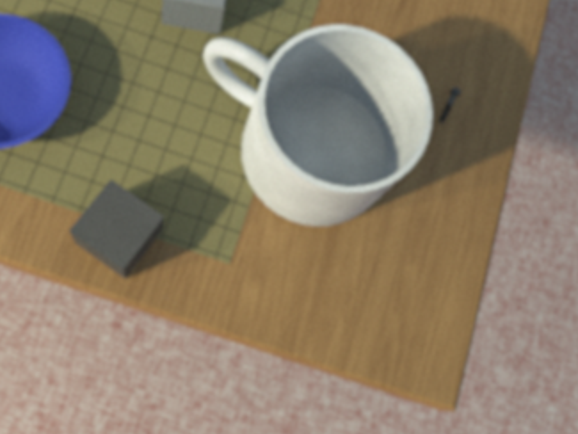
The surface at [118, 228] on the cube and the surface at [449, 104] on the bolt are 21.6 cm apart.
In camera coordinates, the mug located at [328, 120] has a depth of 47.8 cm.
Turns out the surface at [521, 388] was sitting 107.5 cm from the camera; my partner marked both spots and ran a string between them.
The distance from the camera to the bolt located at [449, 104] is 47.8 cm.
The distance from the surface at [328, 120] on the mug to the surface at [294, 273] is 9.1 cm.
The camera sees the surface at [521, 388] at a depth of 107.5 cm.
